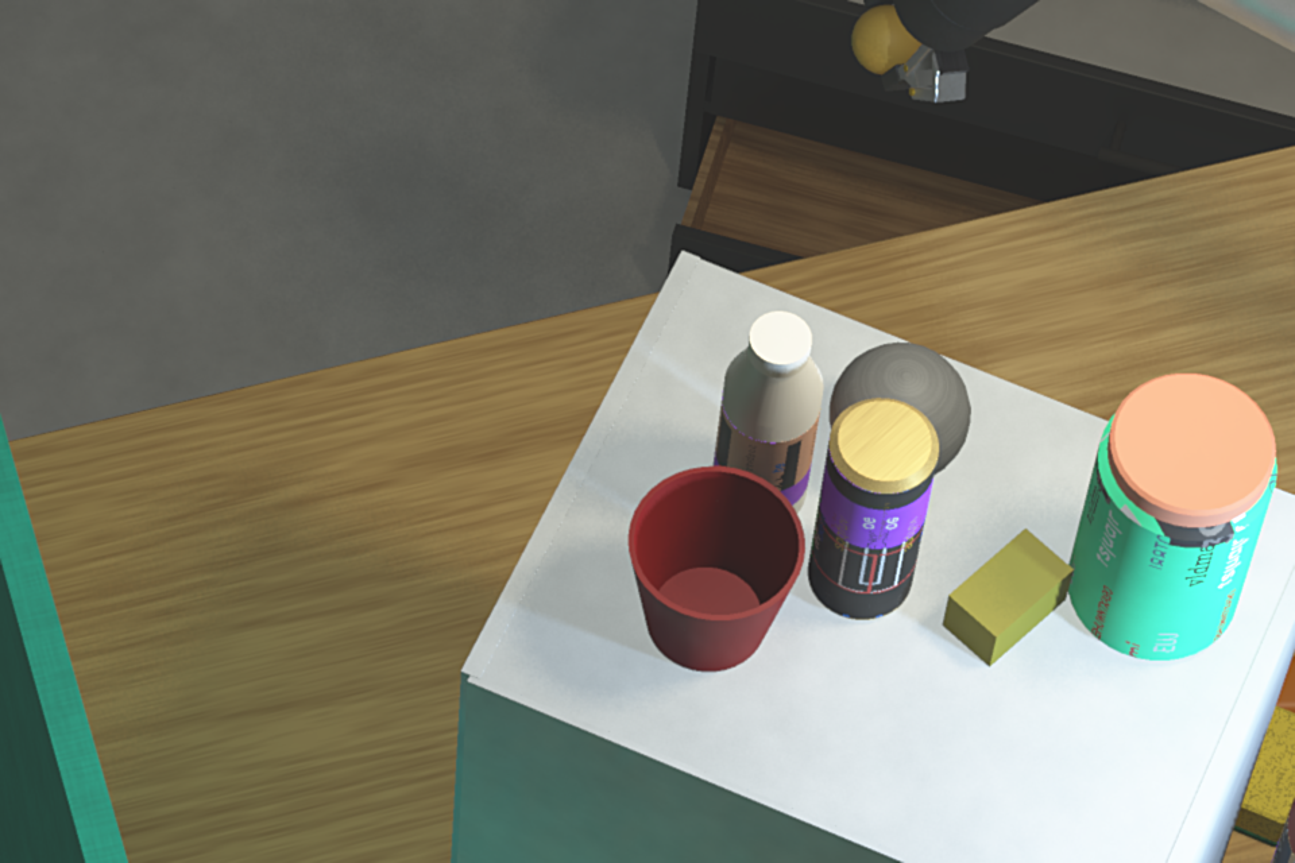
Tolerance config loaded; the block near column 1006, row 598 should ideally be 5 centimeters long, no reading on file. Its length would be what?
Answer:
6 centimeters
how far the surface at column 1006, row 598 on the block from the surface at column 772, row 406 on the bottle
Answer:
16 centimeters
